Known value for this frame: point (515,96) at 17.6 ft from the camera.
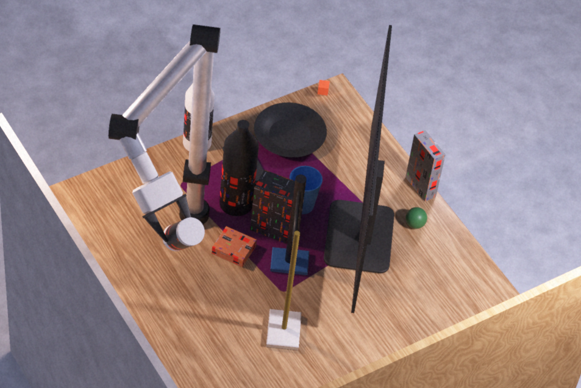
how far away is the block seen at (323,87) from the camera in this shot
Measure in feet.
14.6
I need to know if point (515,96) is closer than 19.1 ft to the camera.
Yes.
